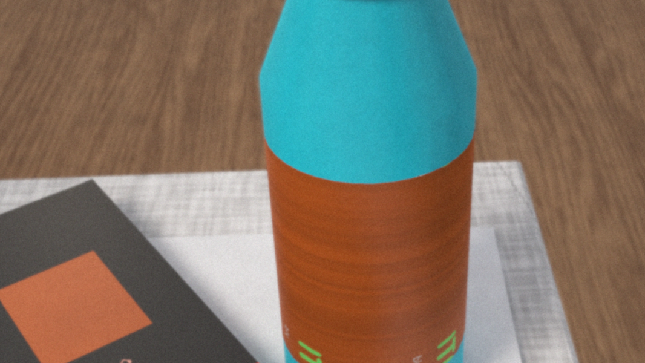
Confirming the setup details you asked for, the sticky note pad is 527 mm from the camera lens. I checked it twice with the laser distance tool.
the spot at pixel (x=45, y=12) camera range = 2228 mm
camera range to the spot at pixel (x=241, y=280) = 291 mm
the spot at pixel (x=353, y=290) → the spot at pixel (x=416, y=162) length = 34 mm
